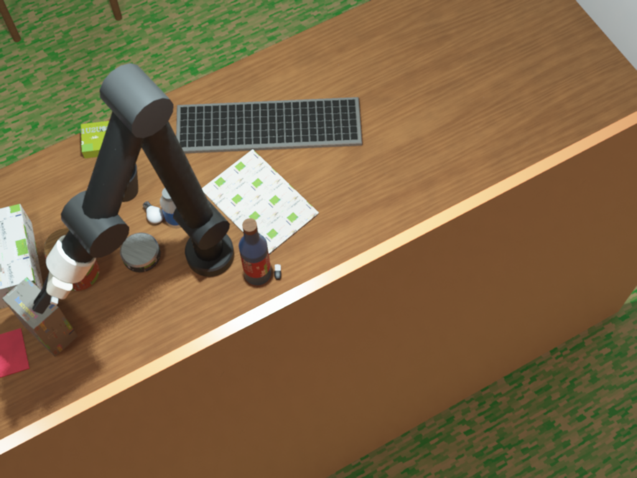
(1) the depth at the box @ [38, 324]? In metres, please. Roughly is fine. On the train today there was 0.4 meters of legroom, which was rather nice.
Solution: 1.9 meters.
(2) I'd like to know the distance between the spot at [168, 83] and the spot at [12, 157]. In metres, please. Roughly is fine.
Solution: 0.6 meters.
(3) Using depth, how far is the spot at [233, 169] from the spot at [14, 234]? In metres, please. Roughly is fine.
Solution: 0.5 meters.
